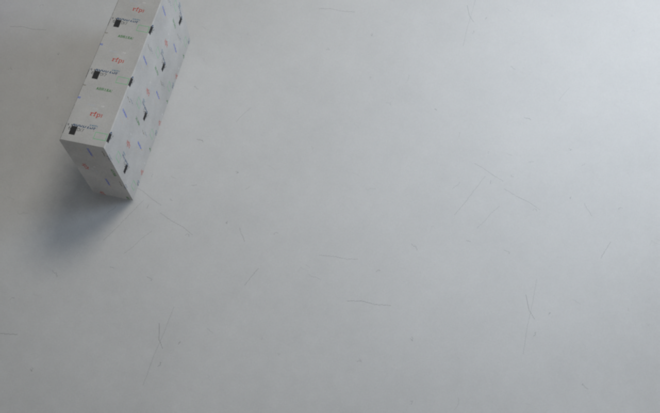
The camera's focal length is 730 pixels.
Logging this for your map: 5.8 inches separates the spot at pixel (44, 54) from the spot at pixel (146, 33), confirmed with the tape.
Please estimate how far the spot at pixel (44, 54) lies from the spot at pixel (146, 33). Based on your figure, 5.8 inches.
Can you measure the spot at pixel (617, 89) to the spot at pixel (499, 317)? I get 9.3 inches.
